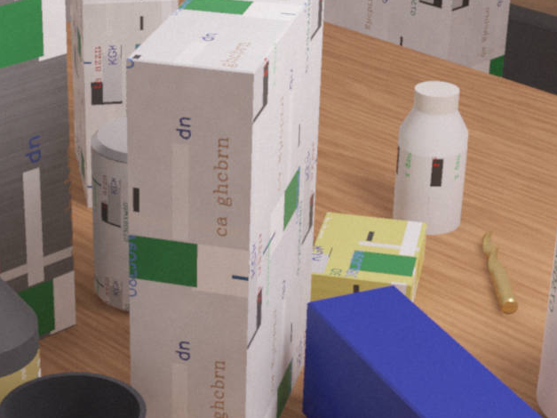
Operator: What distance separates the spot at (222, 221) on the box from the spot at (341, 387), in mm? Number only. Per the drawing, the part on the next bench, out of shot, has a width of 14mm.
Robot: 137
